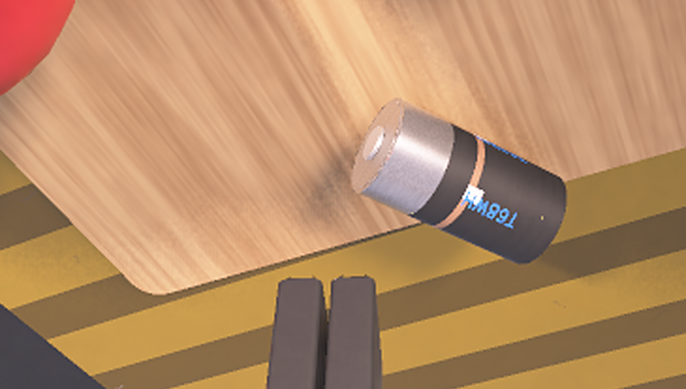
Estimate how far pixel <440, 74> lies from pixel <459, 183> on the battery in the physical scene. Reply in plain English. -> My estimate is 2.8 cm.
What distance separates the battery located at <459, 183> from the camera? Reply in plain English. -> I'd estimate 20.1 cm.
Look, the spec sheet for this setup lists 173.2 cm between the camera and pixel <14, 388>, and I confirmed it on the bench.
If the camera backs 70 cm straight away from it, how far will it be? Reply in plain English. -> Going by the figure you gave, it's 243.2 cm.
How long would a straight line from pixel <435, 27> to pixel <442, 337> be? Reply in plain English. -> It comes to 12.3 cm.
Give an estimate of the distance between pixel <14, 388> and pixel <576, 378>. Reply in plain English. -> Straight line: 164.7 cm.
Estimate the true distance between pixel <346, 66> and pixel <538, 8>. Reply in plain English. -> I get 4.9 cm.
